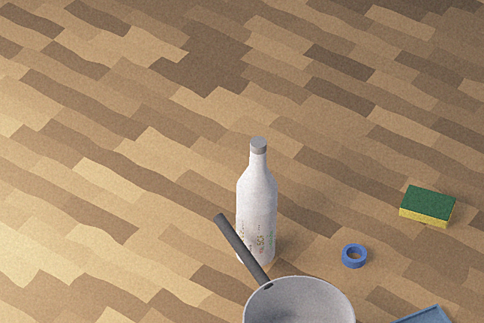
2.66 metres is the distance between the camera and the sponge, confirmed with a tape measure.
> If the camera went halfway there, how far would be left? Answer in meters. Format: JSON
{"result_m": 1.33}
